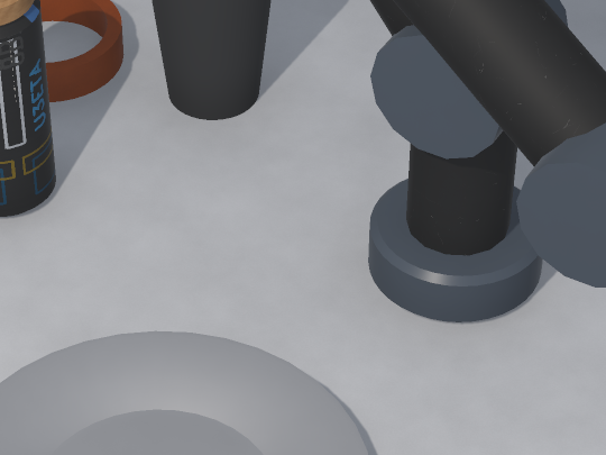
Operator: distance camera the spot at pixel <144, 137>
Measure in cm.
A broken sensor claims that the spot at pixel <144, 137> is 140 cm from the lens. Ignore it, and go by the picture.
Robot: 134.9 cm.
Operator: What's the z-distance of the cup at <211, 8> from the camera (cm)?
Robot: 129.4 cm.
